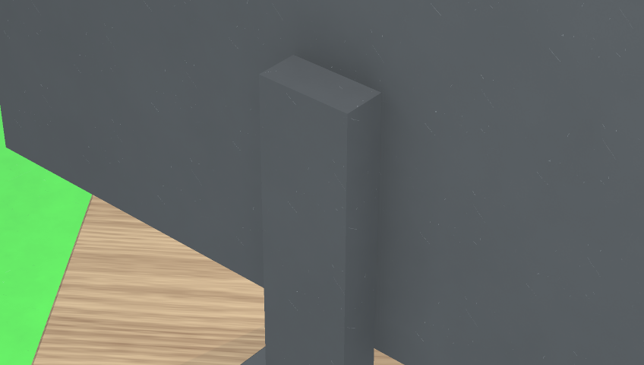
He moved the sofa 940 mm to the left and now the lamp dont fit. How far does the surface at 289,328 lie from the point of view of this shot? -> Estimated at 810 mm.
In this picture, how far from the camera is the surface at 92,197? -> Roughly 1142 mm from the viewpoint.
